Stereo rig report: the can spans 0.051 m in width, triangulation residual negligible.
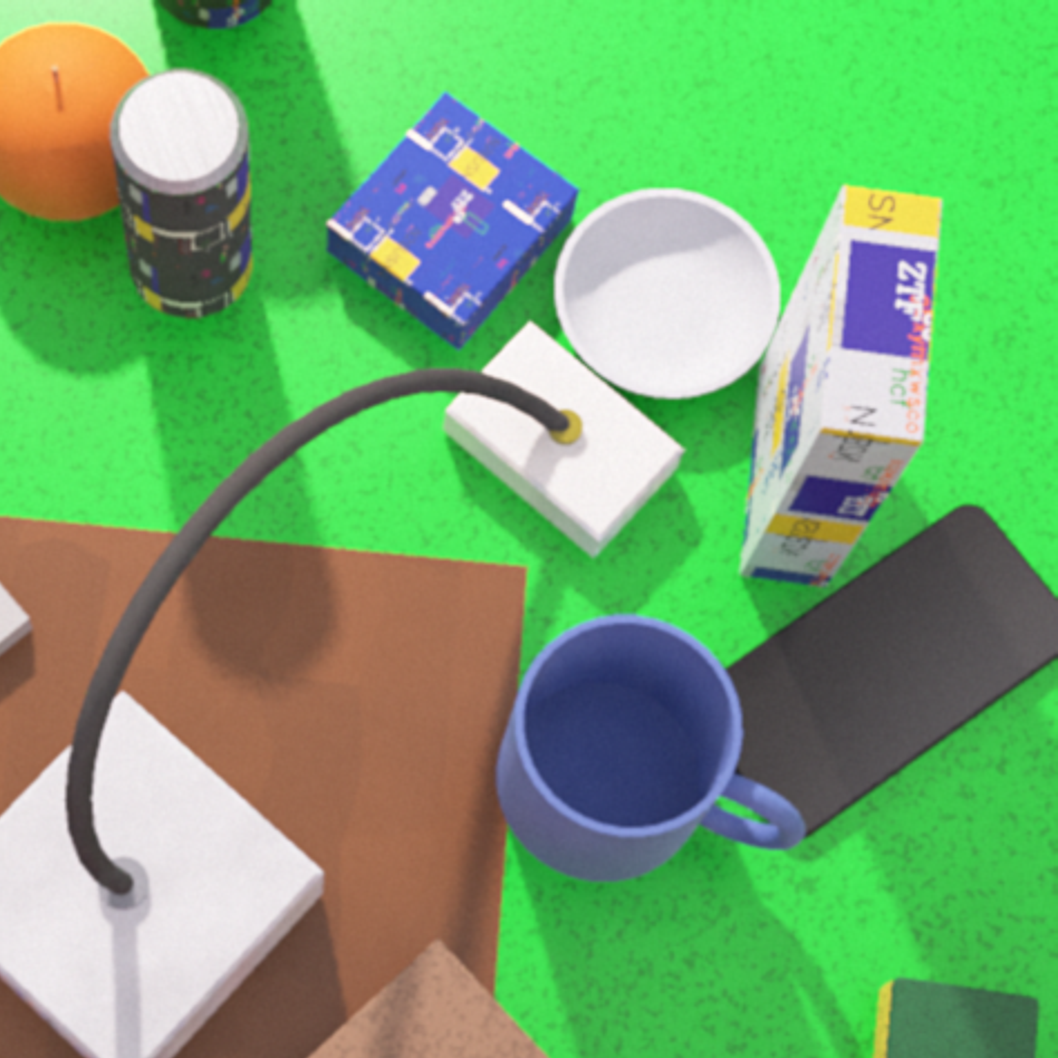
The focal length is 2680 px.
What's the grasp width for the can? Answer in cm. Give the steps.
Real size = 5.1 cm (from the question)
No estimate is needed, so the answer is 5.1 cm.
